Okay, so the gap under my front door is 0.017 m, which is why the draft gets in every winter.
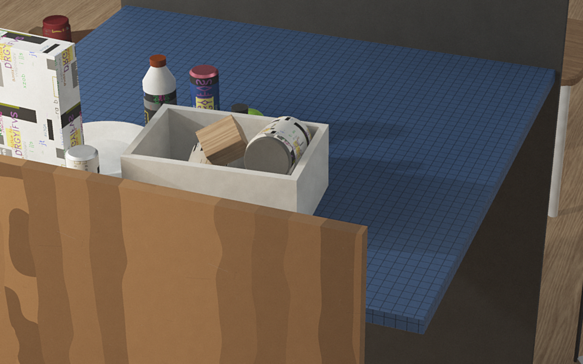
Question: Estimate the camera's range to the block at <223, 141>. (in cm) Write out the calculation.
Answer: Actual size ~ 7.3 cm
Opposite edges: (203, 151), (243, 131)
Apparent size = sqrt((243 - 203)**2 + (151 - 131)**2) = 45 px
Focal length ~ 1370 px
Depth = focal length * actual size / apparent size = 1370 * 7.3 / 45 = 222.2 cm
